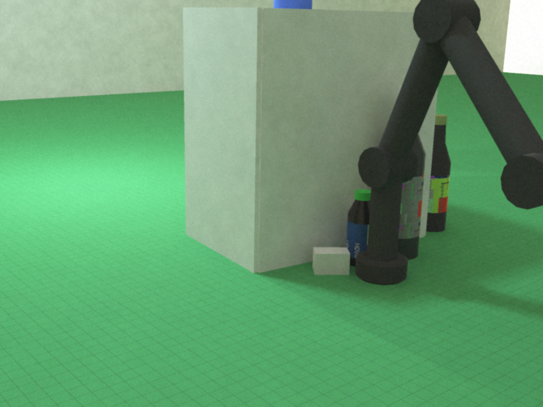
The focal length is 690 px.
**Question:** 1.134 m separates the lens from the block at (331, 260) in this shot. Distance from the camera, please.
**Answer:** 1.134 m.

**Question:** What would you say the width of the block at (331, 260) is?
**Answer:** Around 0.061 m.

